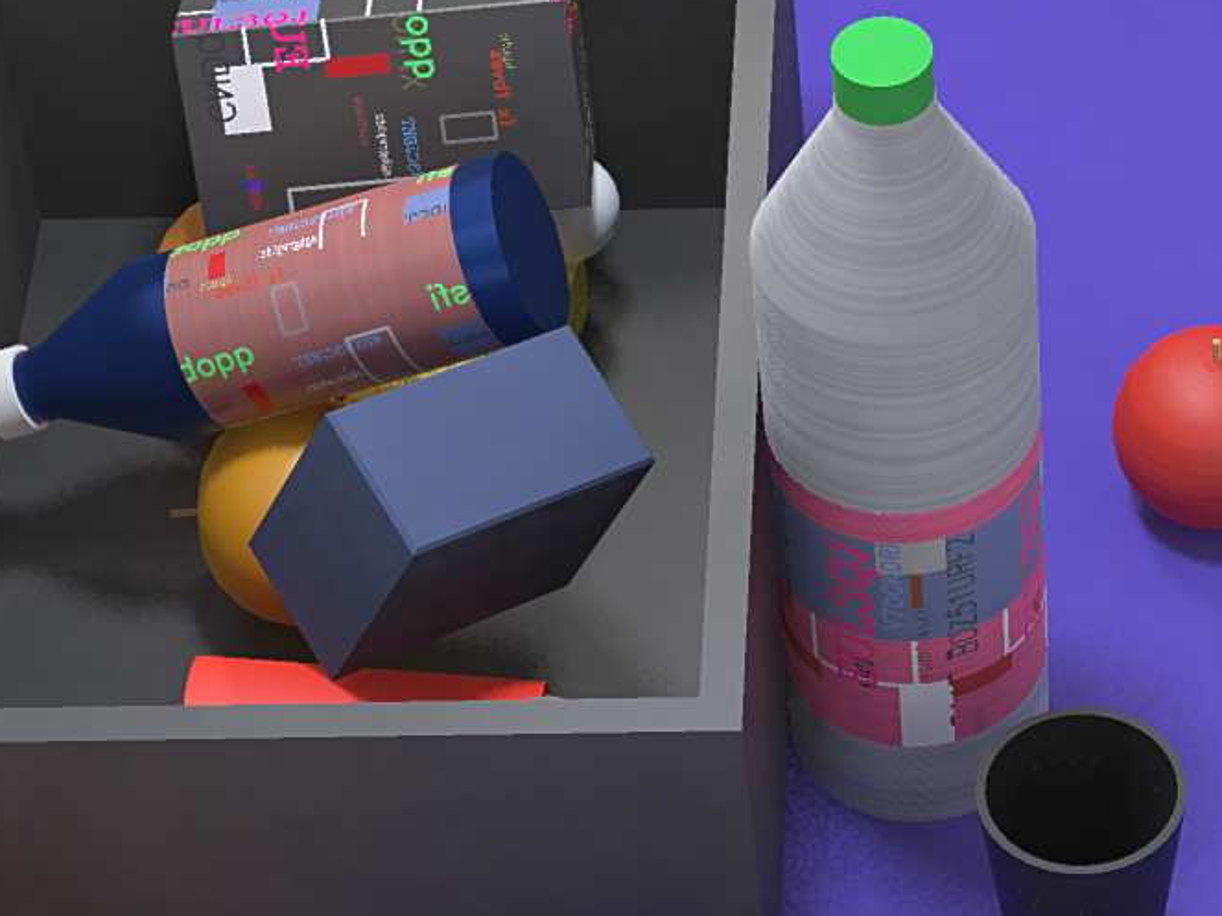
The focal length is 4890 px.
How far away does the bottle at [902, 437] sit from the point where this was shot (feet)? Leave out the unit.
4.9

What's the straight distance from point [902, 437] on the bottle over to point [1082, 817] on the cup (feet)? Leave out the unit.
0.5

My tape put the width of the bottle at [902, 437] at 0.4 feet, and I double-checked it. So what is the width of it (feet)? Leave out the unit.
0.4

